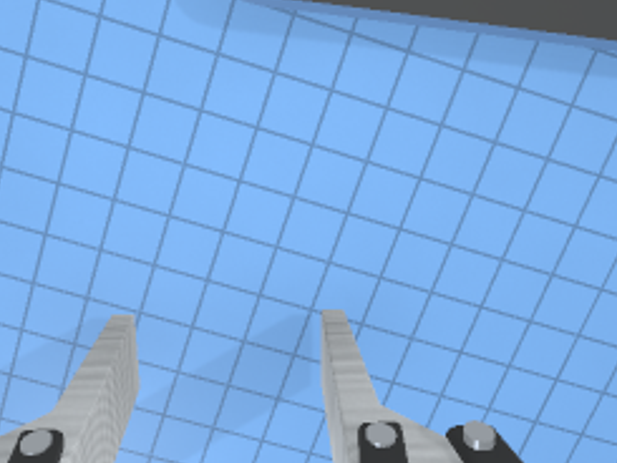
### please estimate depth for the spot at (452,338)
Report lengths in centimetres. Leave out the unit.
14.5

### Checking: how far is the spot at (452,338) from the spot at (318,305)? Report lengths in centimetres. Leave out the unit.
3.4

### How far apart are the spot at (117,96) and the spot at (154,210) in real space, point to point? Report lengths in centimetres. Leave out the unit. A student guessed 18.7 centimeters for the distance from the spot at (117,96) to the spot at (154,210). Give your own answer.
2.7

